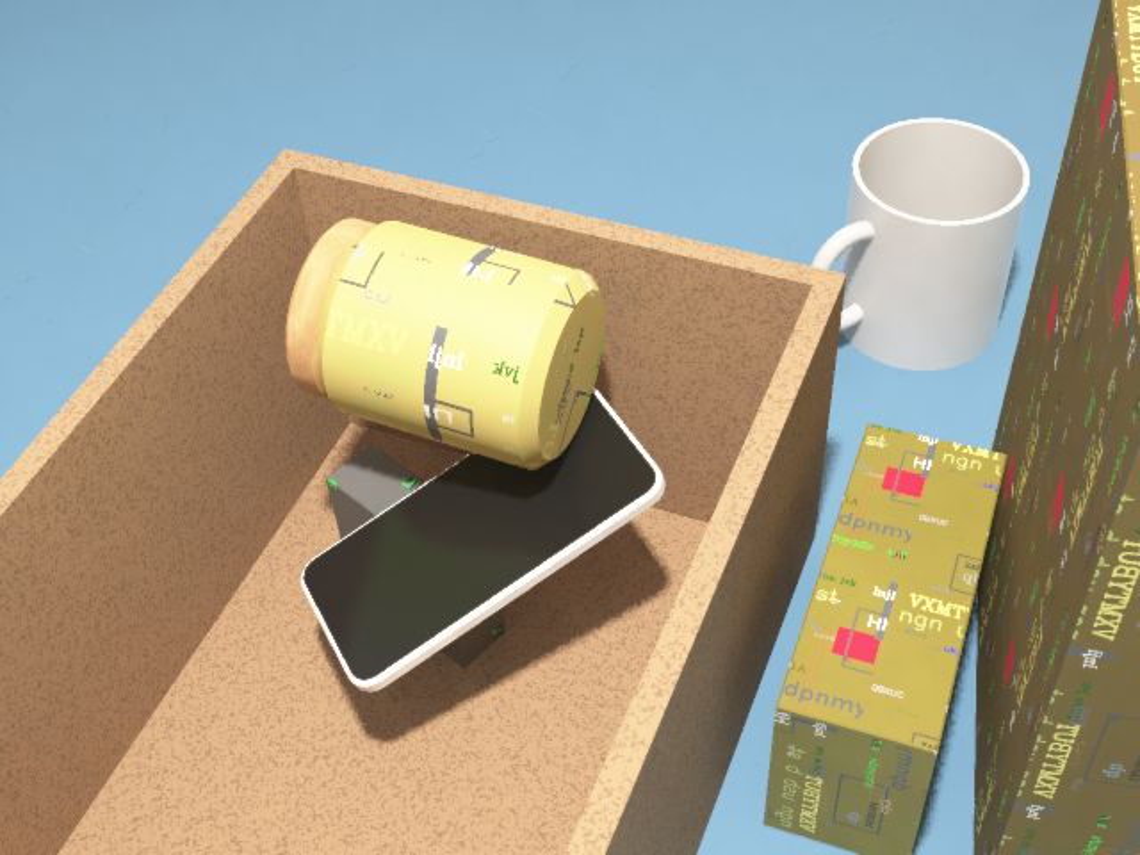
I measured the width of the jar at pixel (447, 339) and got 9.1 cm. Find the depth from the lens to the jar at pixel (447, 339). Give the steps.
Real size ≈ 9.1 cm (your figure)
Edges: (414, 434), (473, 243)
Apparent size = √((473 − 414)² + (434 − 243)²) = 200 px
Focal length ≈ 1500 px
Depth = focal length × real size ÷ apparent size = 1500 × 9.1 ÷ 200 = 68.2 cm
